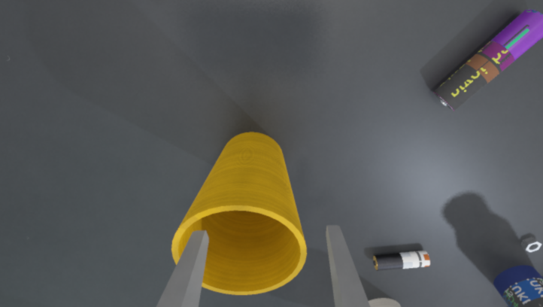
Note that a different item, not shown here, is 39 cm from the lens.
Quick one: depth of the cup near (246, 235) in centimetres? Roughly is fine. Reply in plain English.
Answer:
The range from the camera to the cup near (246, 235) is 18 cm.
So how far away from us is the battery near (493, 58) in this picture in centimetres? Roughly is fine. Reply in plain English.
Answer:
The camera sees the battery near (493, 58) at a depth of 16 cm.
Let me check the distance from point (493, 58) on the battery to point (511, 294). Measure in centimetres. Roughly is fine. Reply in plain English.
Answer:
Going straight from point (493, 58) on the battery to point (511, 294) covers 26 cm.
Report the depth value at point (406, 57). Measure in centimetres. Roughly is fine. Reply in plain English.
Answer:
Point (406, 57) is at a depth of 17 cm.
